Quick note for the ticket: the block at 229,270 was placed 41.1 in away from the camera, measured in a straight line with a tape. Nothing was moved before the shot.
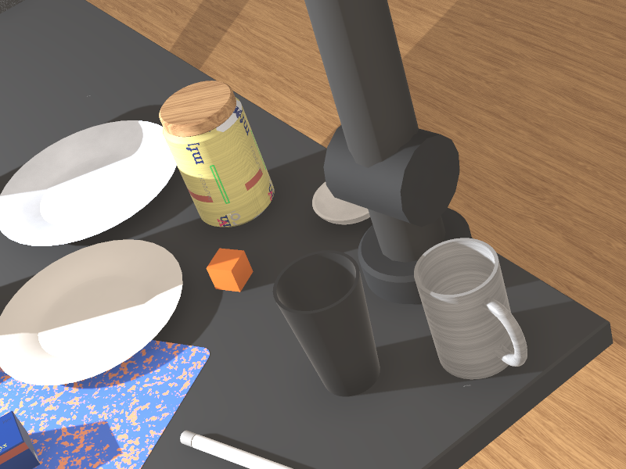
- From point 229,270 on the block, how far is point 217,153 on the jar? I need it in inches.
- I get 4.7 in.
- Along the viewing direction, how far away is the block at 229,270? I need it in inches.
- Using the given value, 41.1 in.
